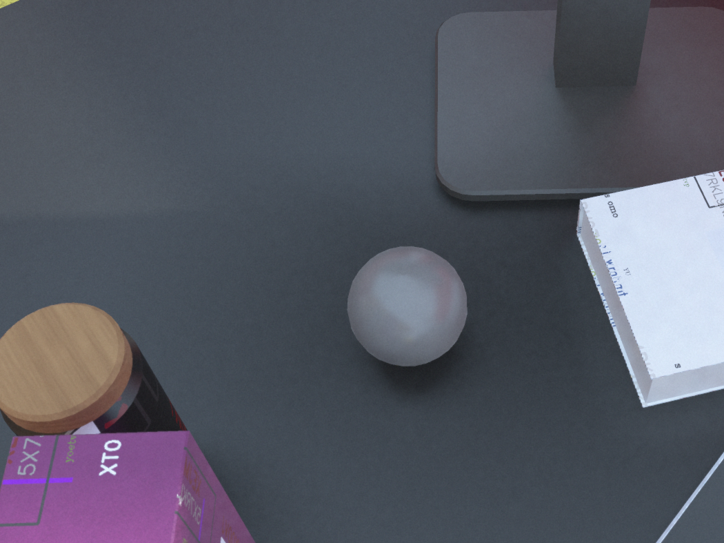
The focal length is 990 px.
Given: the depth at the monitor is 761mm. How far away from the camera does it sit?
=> 761mm.
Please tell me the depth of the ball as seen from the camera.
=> 590mm.
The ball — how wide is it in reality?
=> 73mm.
